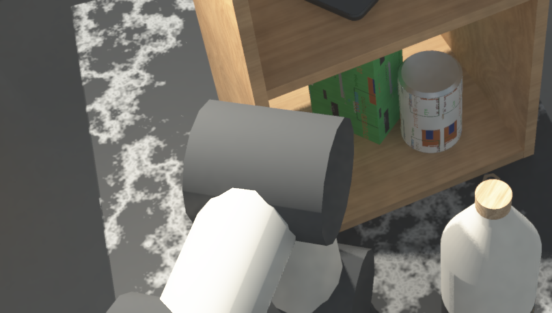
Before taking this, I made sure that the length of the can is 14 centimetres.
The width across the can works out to 8 centimetres.
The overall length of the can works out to 14 centimetres.
